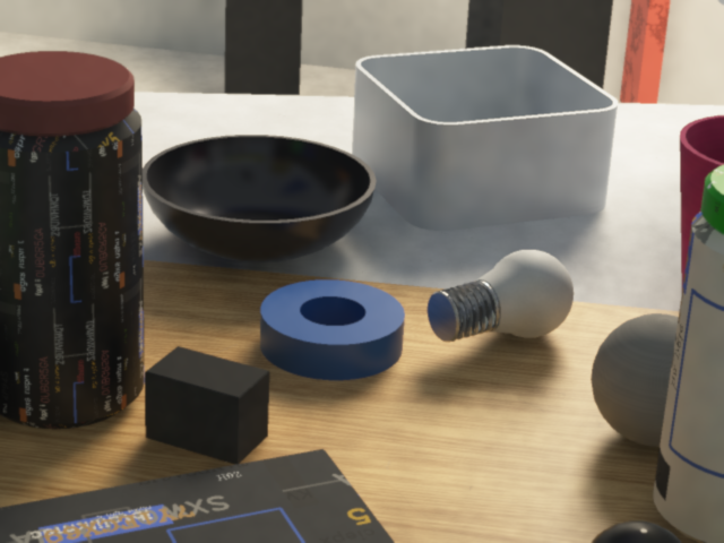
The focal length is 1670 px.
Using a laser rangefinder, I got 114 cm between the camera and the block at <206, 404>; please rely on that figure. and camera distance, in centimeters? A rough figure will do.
Based on your figure, 114 cm.

